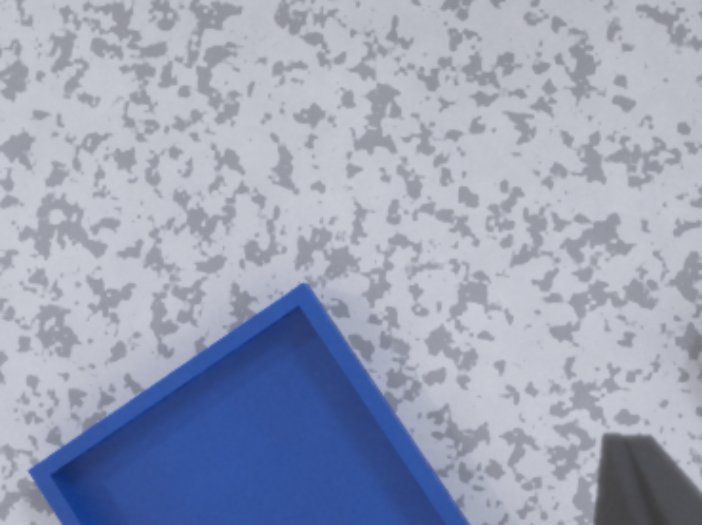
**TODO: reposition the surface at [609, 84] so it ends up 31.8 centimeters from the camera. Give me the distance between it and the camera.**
36 centimeters

